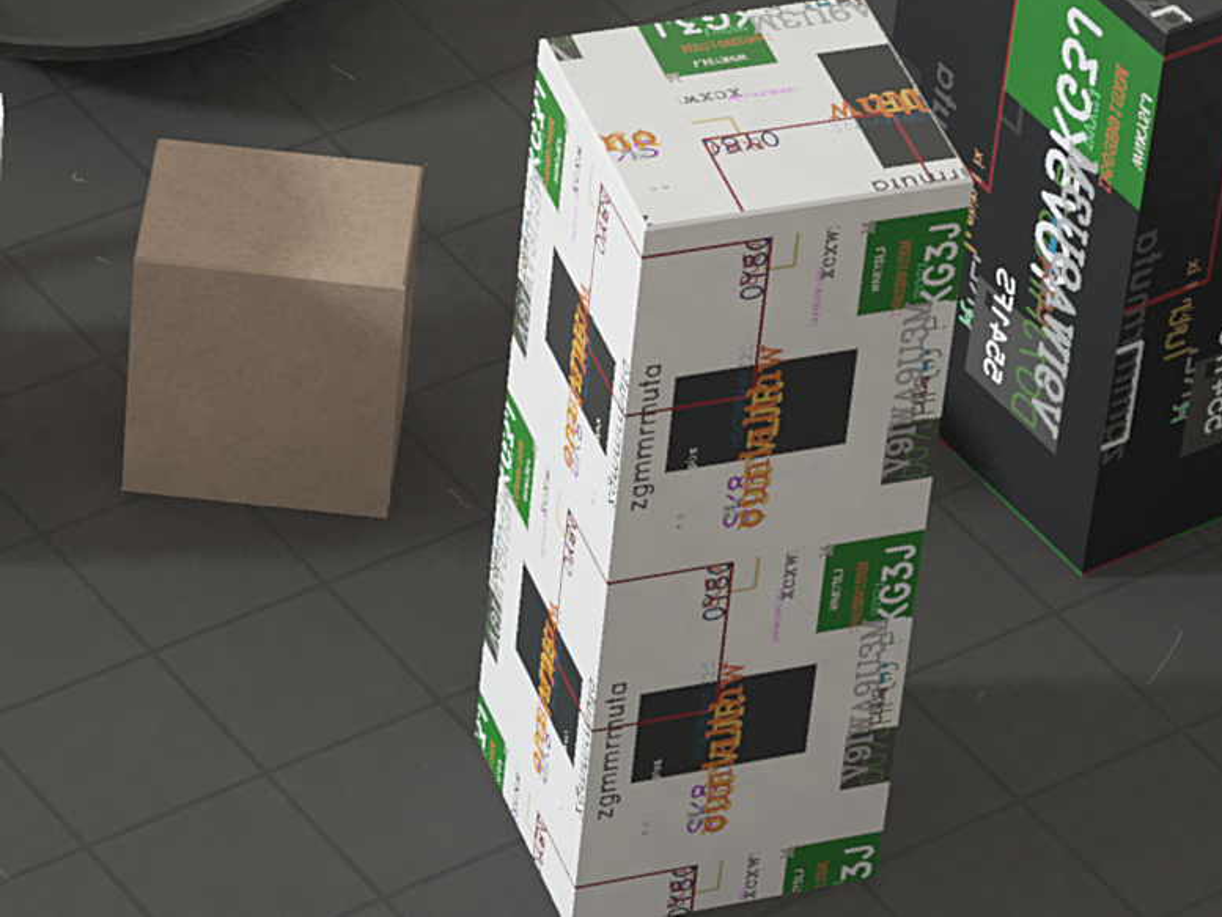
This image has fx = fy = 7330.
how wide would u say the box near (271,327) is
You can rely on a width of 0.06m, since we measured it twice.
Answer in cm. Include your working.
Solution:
Real size ≈ 6.0 cm (from the question)
There's nothing to calculate: the width is 6.0 cm.
